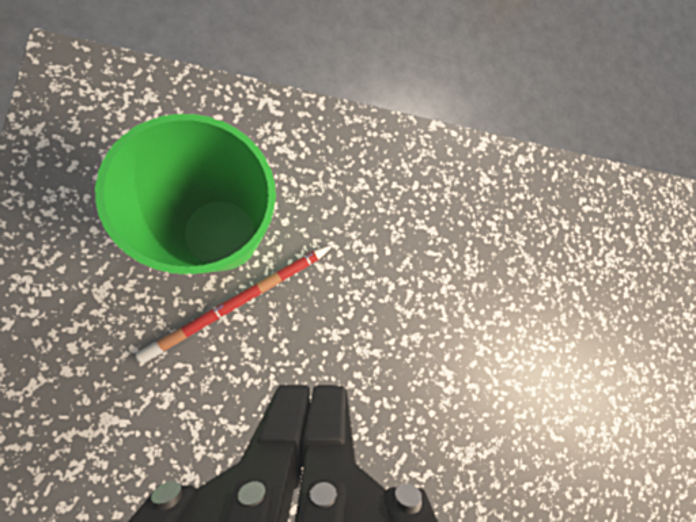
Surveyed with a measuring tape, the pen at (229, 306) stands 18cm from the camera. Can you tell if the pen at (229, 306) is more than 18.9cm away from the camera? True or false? False.
